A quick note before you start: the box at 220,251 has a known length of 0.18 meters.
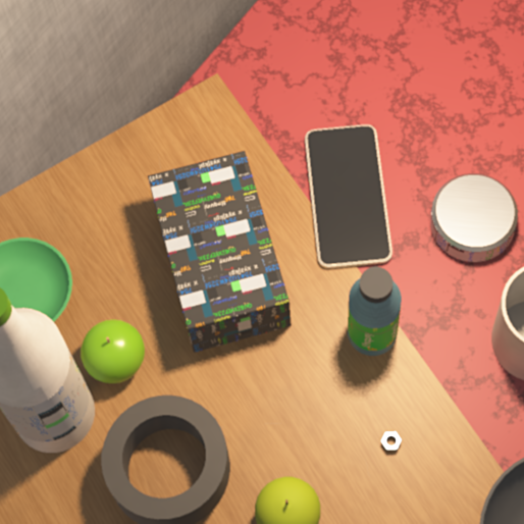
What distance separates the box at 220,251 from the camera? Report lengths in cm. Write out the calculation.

Actual span ≈ 18.0 cm (as stated)
Endpoints: (198, 162), (244, 337)
Apparent span = √((244 - 198)² + (337 - 162)²) = 181 px
Focal length ≈ 1470 px
Distance from the camera = focal length × actual span / apparent span = 1470 × 18.0 / 181 = 146.2 cm
